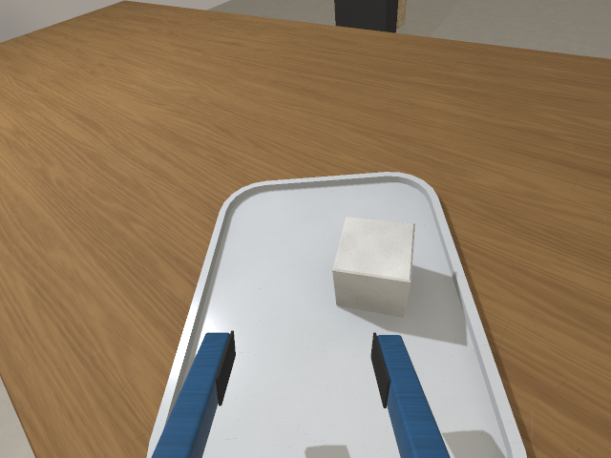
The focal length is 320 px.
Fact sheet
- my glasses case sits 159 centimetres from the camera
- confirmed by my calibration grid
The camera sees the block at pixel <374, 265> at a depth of 21 centimetres.
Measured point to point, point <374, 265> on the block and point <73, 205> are 36 centimetres apart.
